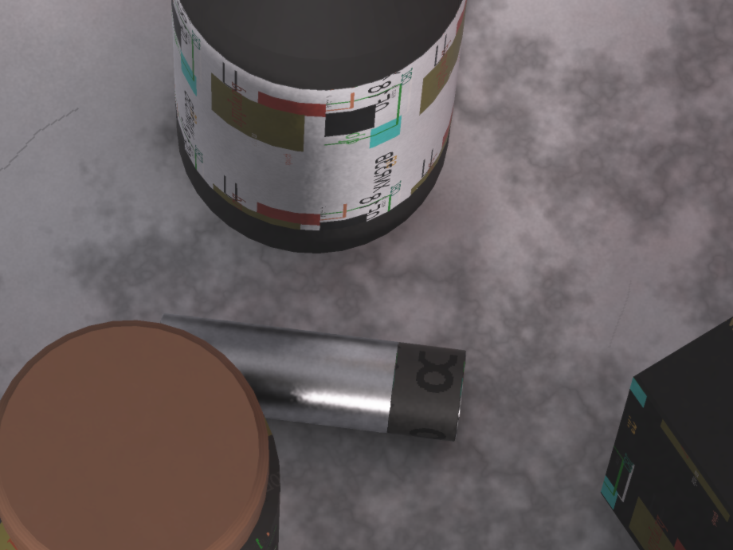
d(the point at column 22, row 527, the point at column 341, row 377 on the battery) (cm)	13.4
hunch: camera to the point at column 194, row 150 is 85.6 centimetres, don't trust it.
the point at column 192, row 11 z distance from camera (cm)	82.9
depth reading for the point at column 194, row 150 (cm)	90.2
